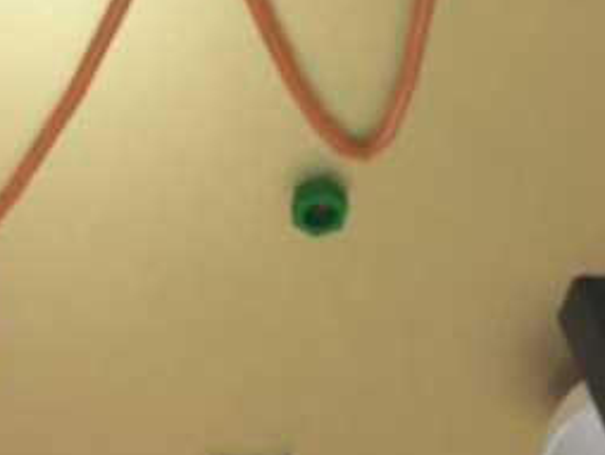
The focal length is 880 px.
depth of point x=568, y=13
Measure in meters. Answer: 0.244
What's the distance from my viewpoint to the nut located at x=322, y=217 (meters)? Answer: 0.282
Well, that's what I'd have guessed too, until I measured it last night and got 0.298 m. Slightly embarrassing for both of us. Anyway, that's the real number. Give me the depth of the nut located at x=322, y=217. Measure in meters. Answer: 0.298
